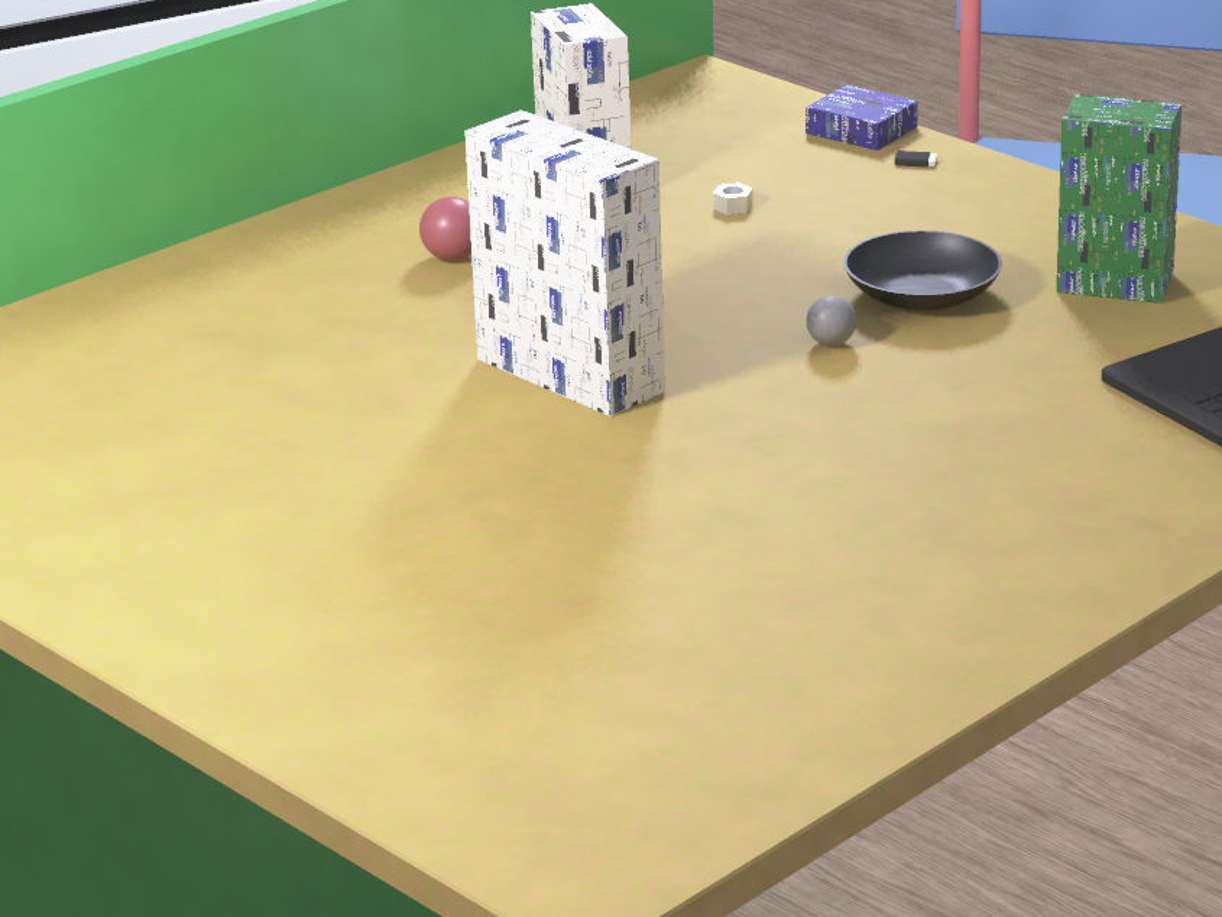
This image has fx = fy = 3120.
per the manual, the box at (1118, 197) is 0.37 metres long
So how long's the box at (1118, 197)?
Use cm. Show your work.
Physical size = 37.0 cm (as stated)
There's nothing to calculate: the length is 37.0 cm.
